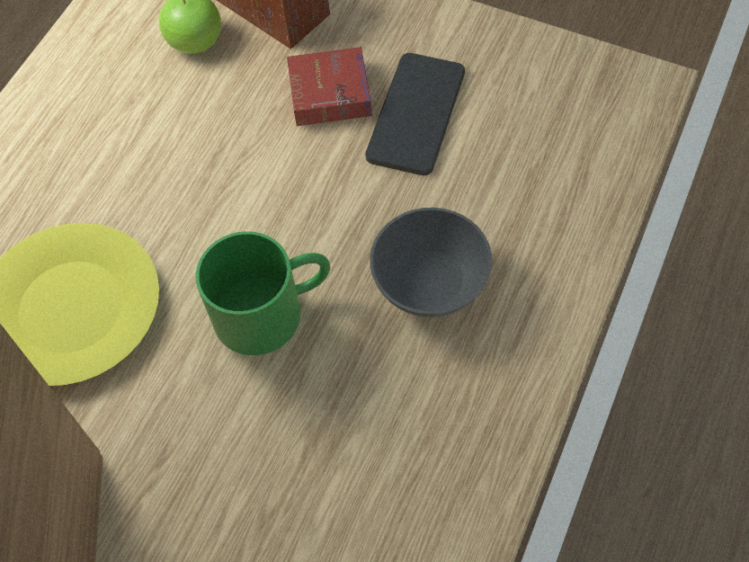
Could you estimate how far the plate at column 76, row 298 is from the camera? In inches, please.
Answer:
approximately 41.4 inches
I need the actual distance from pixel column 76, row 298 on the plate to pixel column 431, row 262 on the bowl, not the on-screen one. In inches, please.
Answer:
approximately 13.6 inches
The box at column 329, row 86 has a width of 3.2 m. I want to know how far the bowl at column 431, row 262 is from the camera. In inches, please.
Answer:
approximately 42.1 inches
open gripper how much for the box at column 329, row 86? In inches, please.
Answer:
Roughly 3.2 inches. The 3.2 m figure must have the wrong number or unit.
